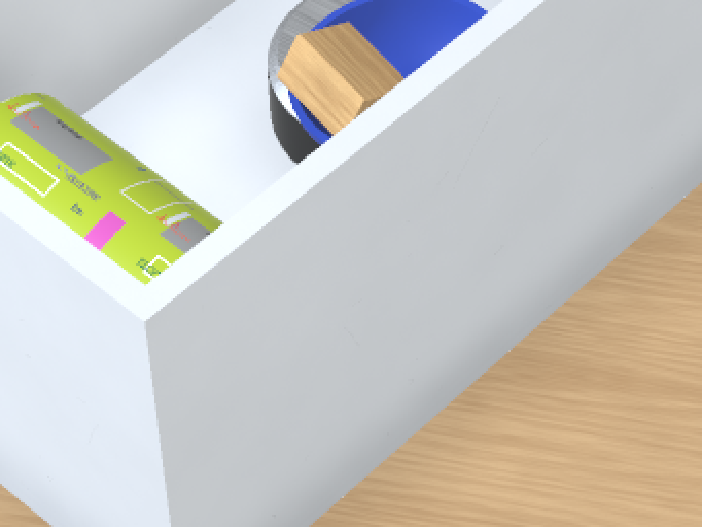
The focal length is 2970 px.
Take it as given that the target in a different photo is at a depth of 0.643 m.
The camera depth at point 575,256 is 1.054 m.
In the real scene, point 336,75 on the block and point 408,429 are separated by 0.125 m, point to point.
